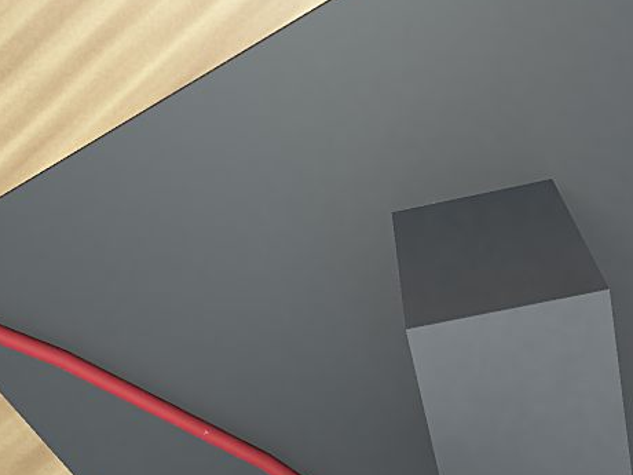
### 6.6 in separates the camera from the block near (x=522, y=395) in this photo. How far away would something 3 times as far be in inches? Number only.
19.8

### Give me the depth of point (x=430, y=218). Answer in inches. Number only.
7.8

